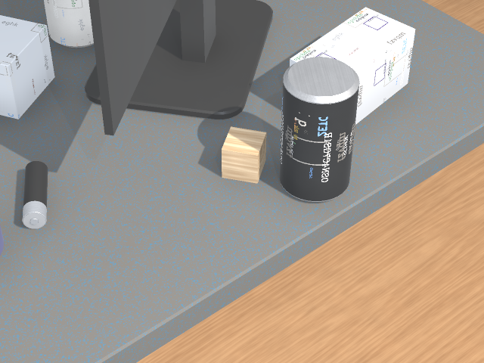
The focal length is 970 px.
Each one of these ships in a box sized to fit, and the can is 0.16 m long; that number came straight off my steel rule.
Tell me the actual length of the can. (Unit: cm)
16 centimetres
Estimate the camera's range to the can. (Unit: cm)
100.7 centimetres
